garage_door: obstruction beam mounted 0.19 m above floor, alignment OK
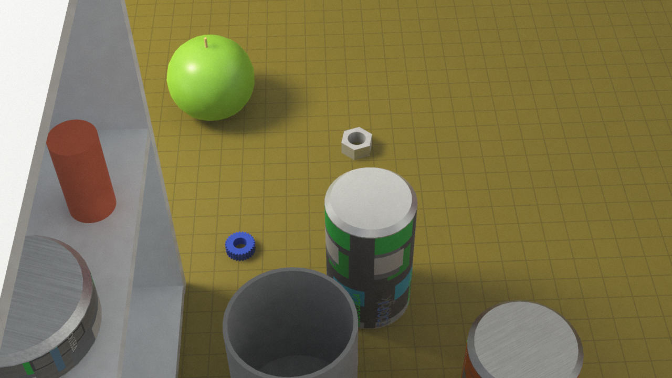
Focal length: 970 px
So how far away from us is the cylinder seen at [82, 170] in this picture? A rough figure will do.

about 0.55 m

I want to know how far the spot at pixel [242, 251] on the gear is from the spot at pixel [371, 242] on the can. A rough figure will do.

about 0.16 m

